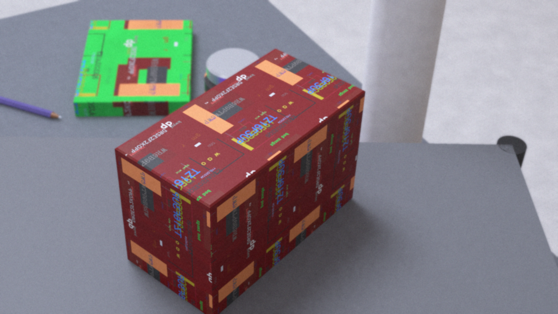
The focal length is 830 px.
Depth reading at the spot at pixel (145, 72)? ~103 cm.
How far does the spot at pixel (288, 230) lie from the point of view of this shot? ~44.2 cm.
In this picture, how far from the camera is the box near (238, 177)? ~38.4 cm.
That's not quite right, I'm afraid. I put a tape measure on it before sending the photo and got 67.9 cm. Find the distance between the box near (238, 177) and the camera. 67.9 cm.
